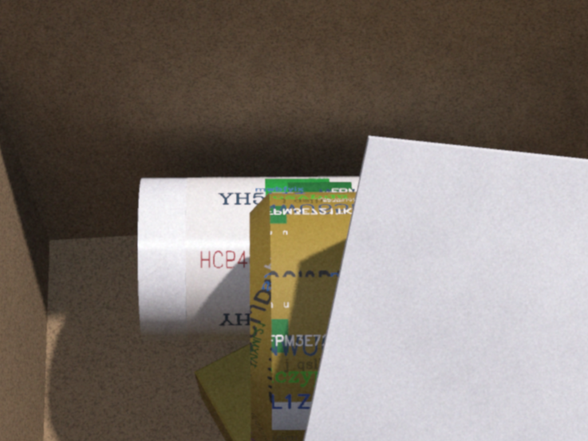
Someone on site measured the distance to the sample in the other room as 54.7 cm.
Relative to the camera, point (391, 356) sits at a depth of 57 cm.
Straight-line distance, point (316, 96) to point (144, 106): 5.6 cm.
